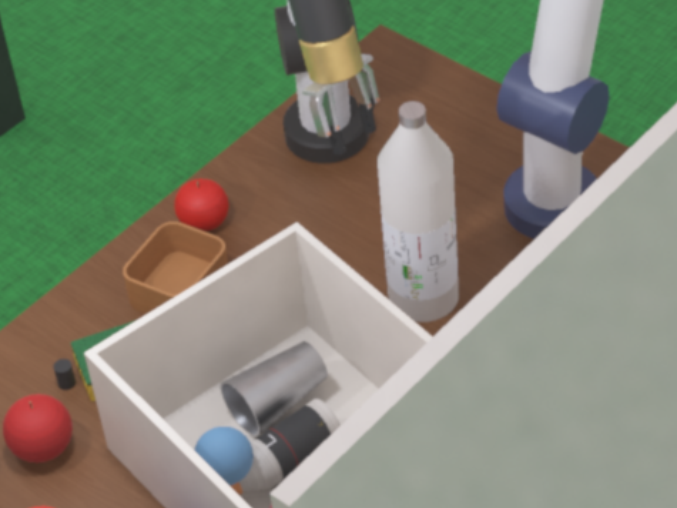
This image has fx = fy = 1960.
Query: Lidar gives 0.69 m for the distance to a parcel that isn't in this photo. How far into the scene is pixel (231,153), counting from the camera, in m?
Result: 2.65
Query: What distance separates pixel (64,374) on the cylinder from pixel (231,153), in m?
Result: 0.44
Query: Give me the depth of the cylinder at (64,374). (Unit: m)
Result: 2.36
